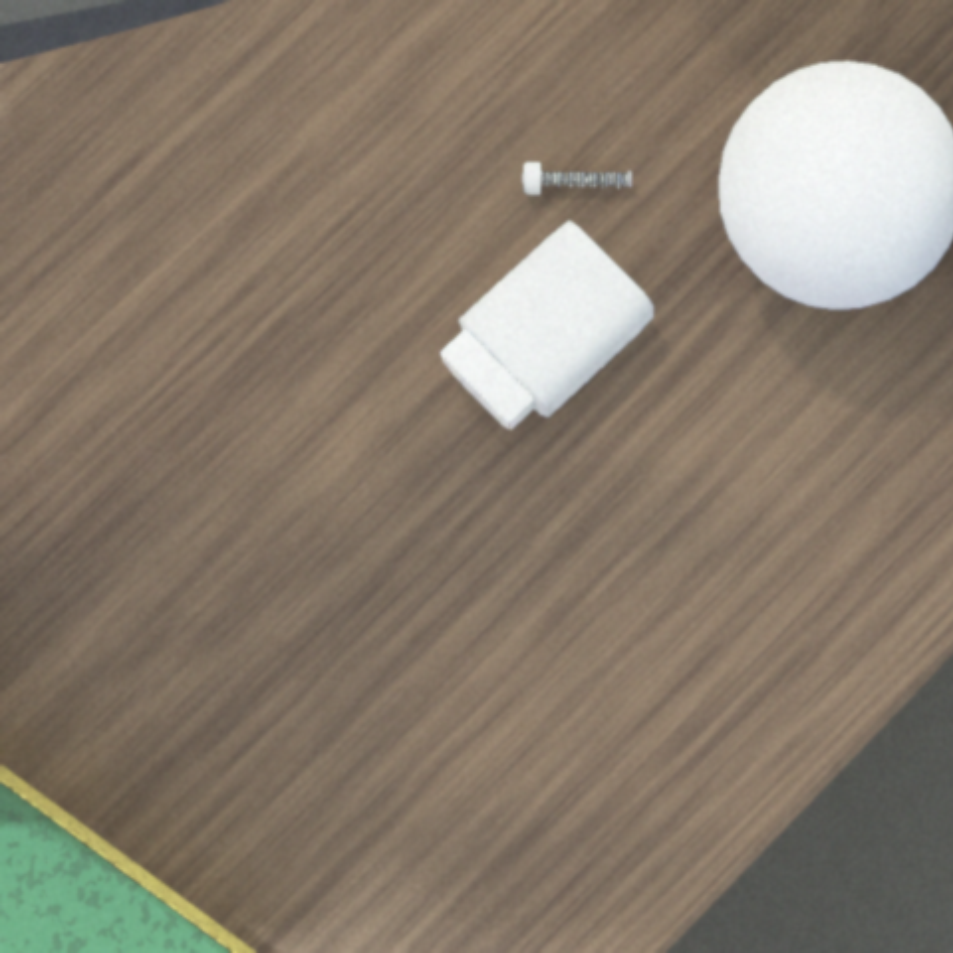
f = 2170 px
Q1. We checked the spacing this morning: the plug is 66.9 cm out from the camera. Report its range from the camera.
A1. 66.9 cm

